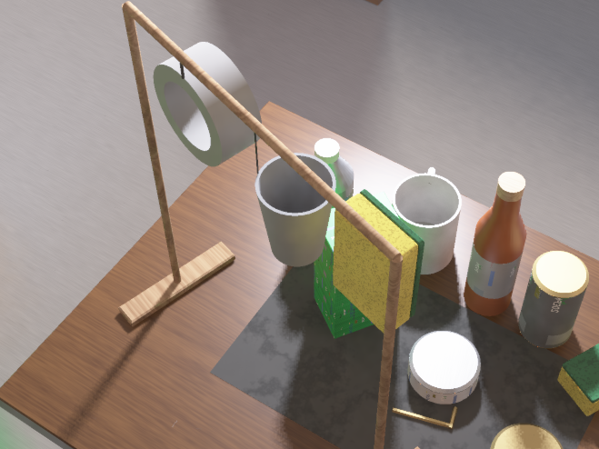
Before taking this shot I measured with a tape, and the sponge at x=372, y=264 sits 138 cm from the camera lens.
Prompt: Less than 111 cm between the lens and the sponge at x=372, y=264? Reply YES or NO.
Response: NO

